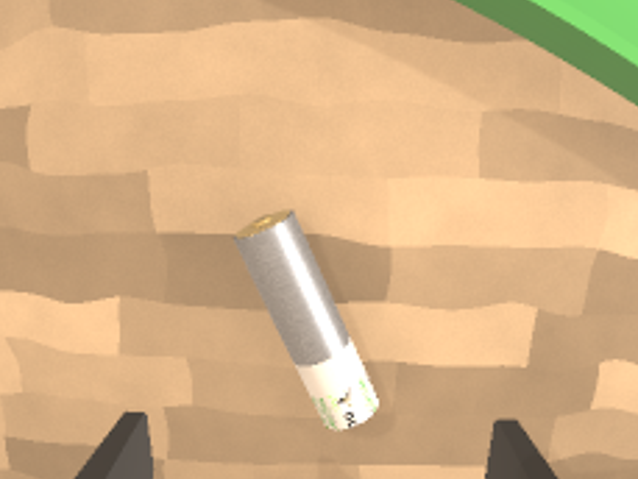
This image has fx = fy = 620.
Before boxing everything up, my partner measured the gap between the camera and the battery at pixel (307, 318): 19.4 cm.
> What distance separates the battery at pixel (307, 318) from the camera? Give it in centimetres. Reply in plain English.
Along the camera's viewing axis, the battery at pixel (307, 318) is 19.4 cm out.
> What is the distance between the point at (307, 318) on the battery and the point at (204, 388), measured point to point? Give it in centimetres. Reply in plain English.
The vector from the point at (307, 318) on the battery to the point at (204, 388) has a length of 6 cm.
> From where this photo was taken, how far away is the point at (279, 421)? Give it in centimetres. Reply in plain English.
The distance between the lens and the point at (279, 421) is 22.9 cm.
